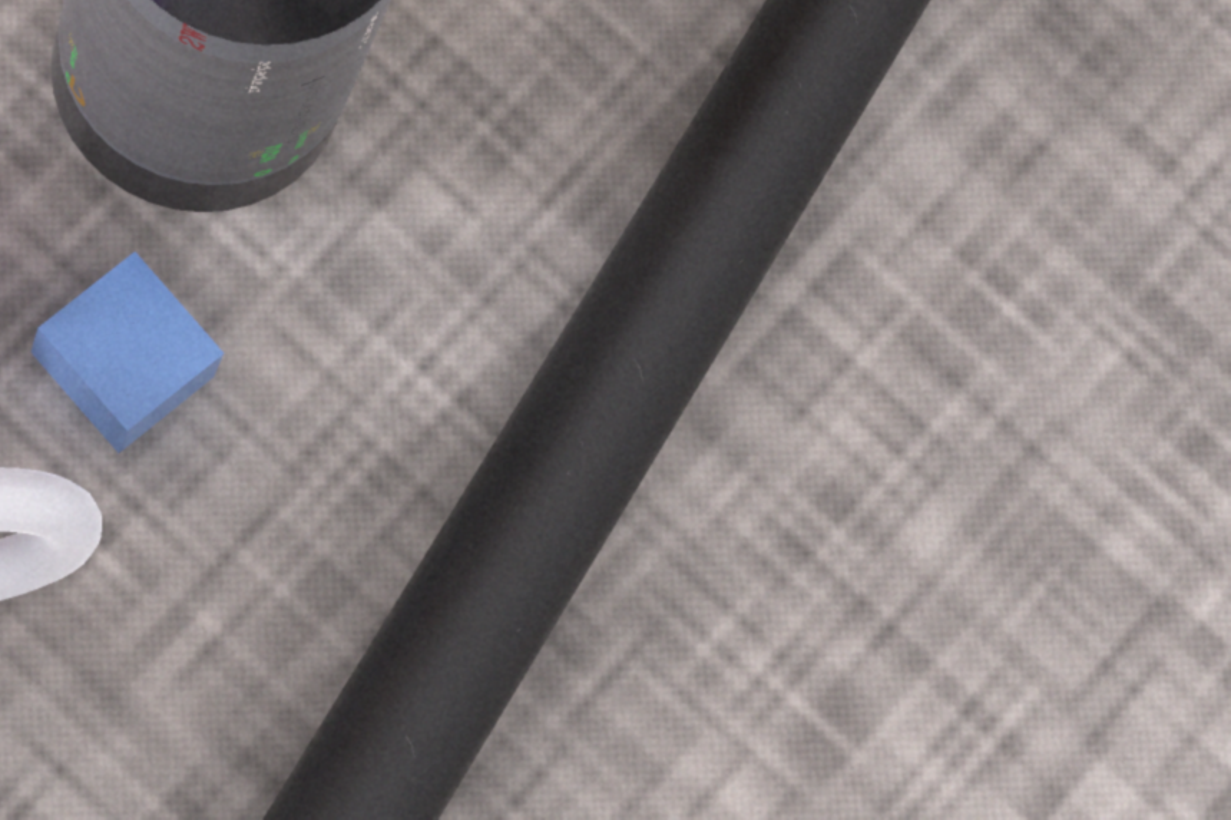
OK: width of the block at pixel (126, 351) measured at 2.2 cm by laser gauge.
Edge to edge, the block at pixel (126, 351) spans 2.2 cm.
